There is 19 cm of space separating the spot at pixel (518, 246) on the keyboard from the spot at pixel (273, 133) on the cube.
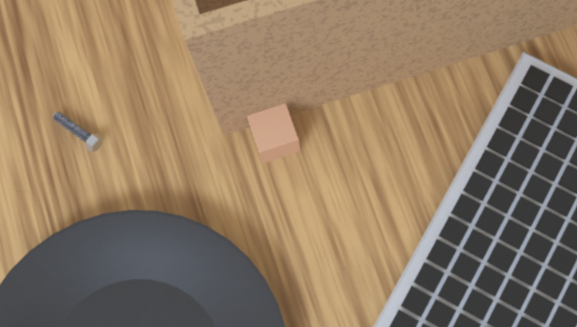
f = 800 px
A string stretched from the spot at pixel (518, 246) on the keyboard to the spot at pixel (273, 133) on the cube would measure 19 cm.
